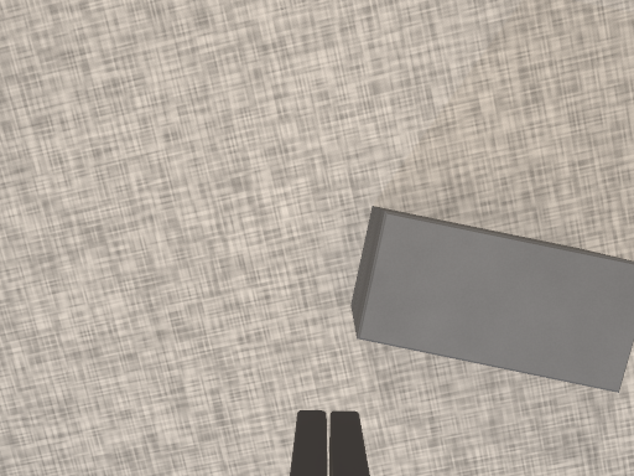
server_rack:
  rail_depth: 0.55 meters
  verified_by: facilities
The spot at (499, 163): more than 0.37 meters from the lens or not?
No.
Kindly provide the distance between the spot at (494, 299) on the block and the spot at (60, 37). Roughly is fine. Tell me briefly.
About 0.25 meters apart.
